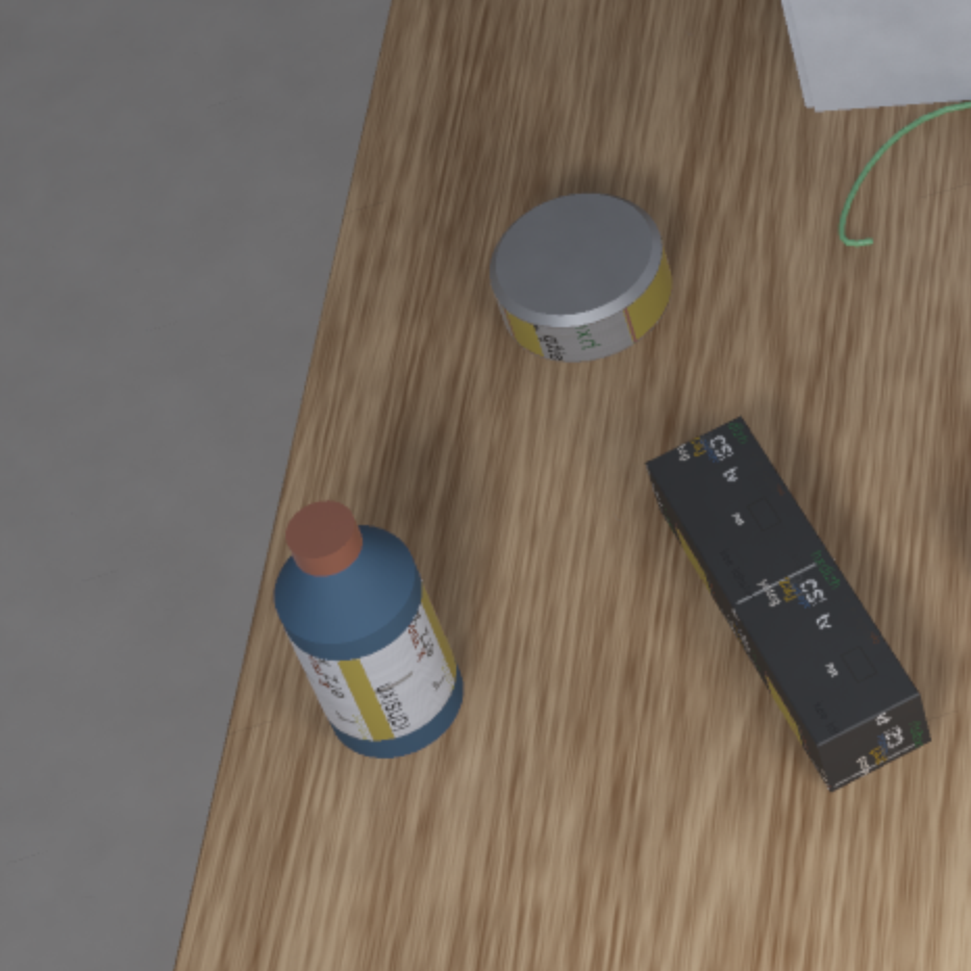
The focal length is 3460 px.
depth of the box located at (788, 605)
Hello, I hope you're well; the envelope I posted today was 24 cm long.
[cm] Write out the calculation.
Physical size ~ 5.3 cm
Edges: (736, 633), (840, 571)
Apparent size = sqrt((840 - 736)**2 + (633 - 571)**2) = 121 px
Distance = focal length * physical size / apparent size = 3460 * 5.3 / 121 = 151.6 cm
